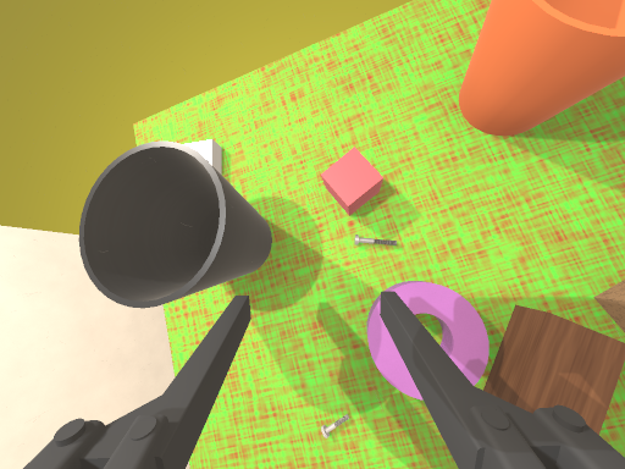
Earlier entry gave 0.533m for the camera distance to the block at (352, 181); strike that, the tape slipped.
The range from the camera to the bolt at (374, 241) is 0.176m.
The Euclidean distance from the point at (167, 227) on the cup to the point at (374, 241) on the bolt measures 0.146m.
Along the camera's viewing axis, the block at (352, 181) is 0.16m out.
